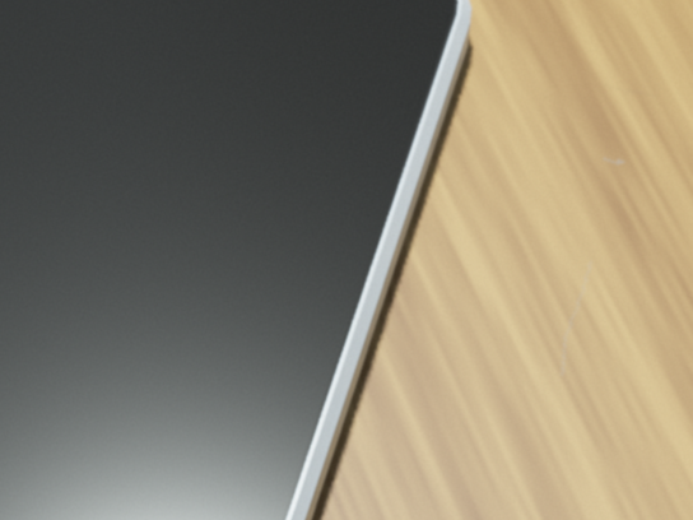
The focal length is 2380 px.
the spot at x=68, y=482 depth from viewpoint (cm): 30.6
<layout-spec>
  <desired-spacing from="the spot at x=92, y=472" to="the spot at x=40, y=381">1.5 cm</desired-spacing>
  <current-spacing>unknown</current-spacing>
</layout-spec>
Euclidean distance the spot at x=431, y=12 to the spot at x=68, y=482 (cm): 9.6
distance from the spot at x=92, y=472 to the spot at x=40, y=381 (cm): 1.6
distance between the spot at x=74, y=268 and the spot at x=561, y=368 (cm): 6.8
